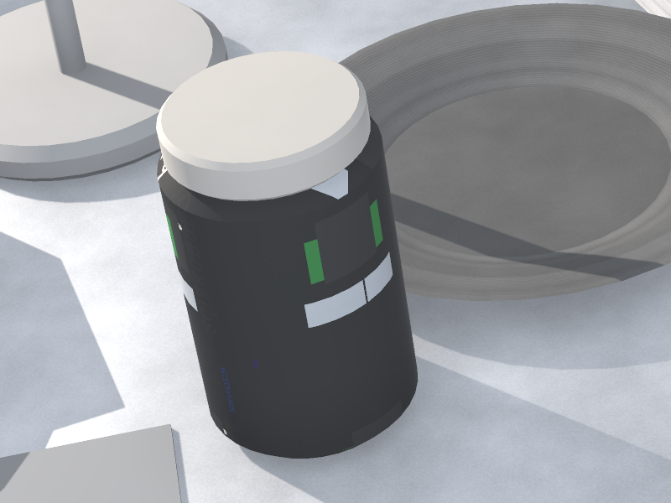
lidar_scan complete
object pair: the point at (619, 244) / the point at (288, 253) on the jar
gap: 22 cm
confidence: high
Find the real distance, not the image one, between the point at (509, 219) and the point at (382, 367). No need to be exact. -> 17 cm
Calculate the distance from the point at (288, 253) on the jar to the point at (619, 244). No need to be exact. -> 22 cm
